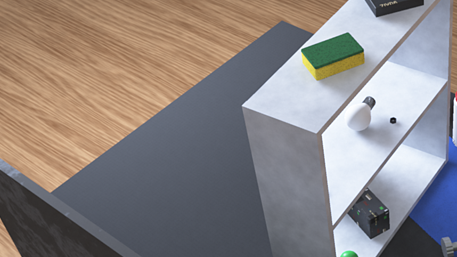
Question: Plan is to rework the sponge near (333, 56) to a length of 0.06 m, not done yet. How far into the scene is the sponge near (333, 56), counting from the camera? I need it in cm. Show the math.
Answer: True size ≈ 10.3 cm
Edges: (305, 66), (360, 45)
Size in the image = √((360 − 305)² + (66 − 45)²) = 59 px
Focal length ≈ 810 px
Distance = focal length × true size ÷ size in the image = 810 × 10.3 ÷ 59 = 141.4 cm
